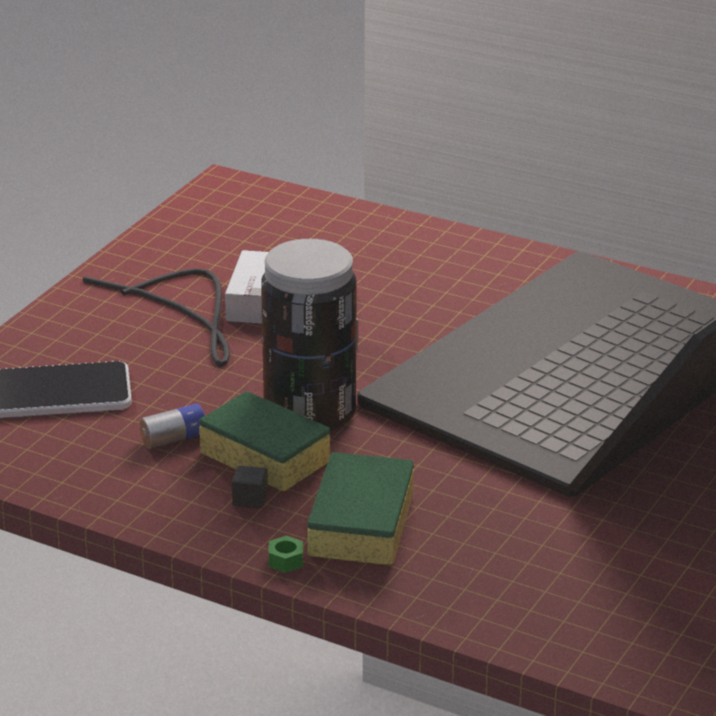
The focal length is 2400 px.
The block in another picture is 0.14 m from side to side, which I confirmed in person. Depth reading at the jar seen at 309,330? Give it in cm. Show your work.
Real size: about 7.5 cm
Opposite edges: (262, 335), (355, 335)
Size in pixels = 355 - 262 = 93 px
Depth = focal length * real size / size in pixels = 2400 * 7.5 / 93 = 193.5 cm
